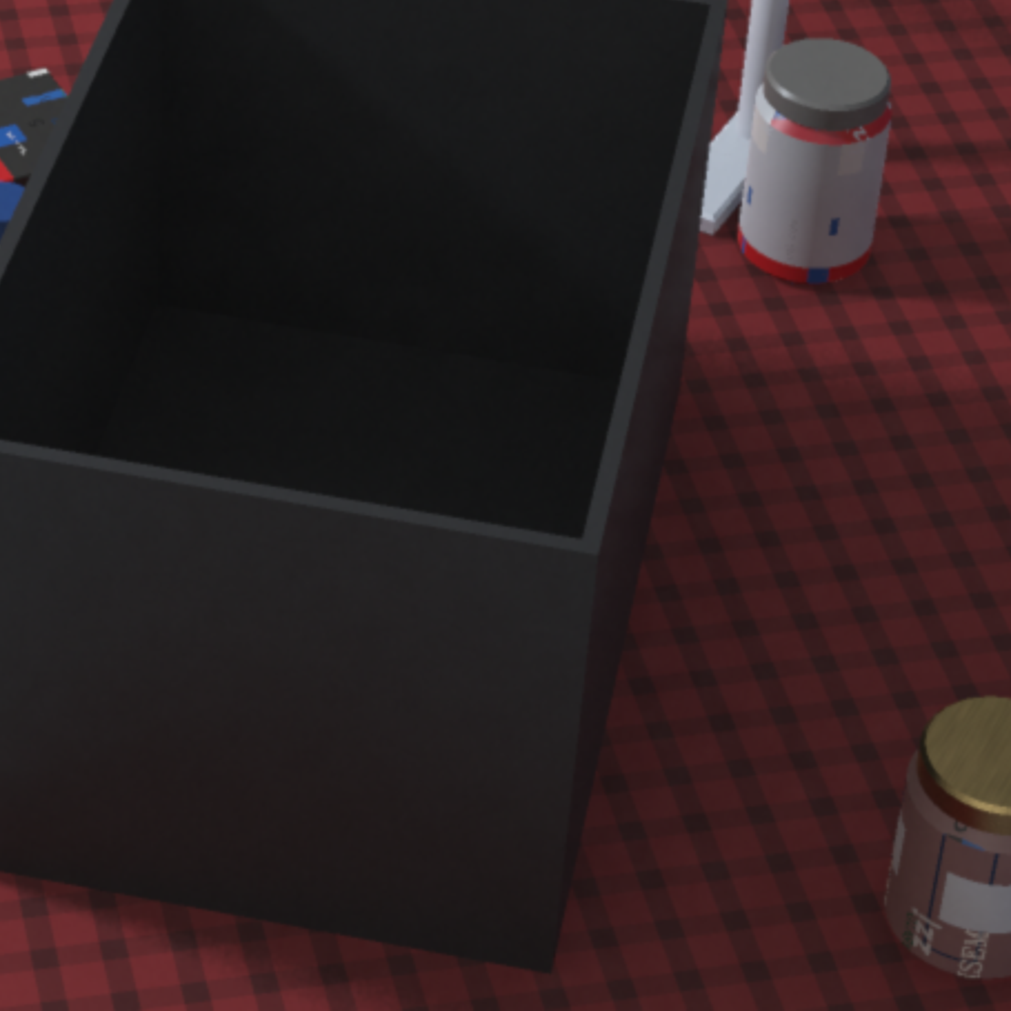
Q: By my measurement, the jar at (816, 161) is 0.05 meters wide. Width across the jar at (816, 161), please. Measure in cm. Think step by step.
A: Physical span = 5.0 cm (as stated)
No estimate is needed, so the answer is 5.0 cm.
